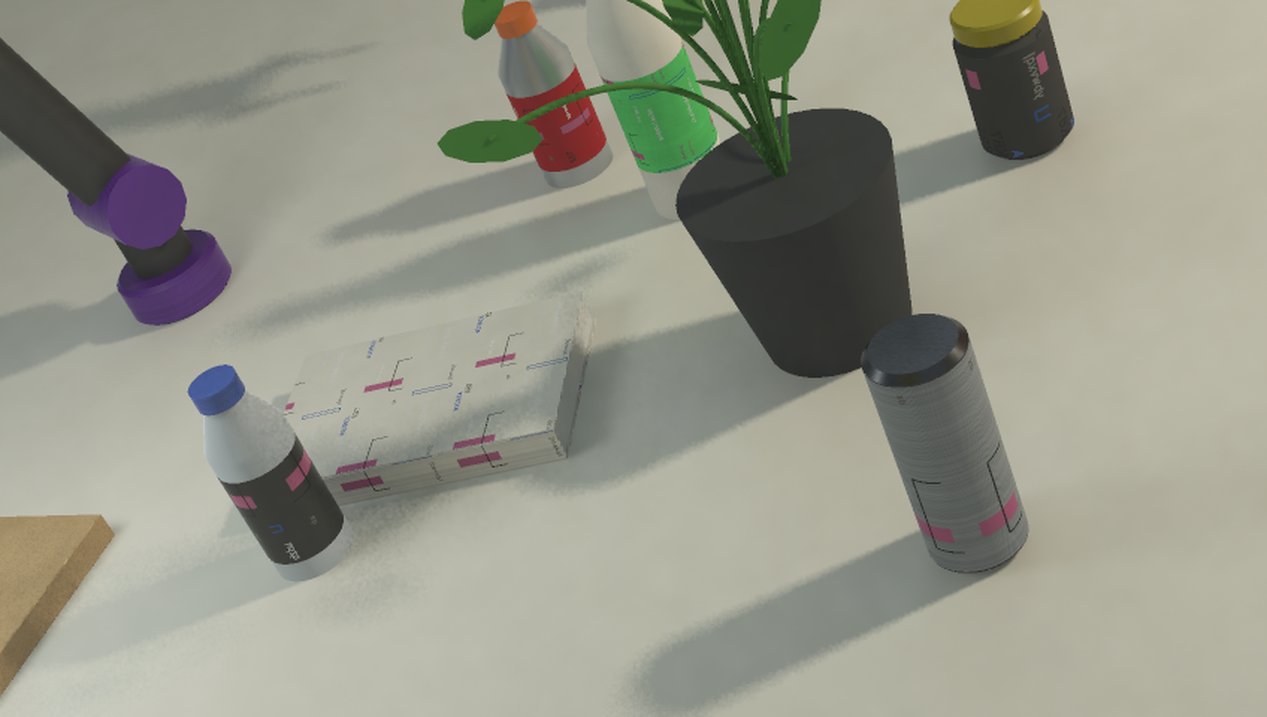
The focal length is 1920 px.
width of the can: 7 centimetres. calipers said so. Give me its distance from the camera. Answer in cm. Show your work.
True size = 7.0 cm (as stated)
Endpoints: (895, 460), (997, 426)
Size in the image = √((997 − 895)² + (460 − 426)²) = 108 px
Distance = focal length × true size / size in the image = 1920 × 7.0 / 108 = 124.4 cm
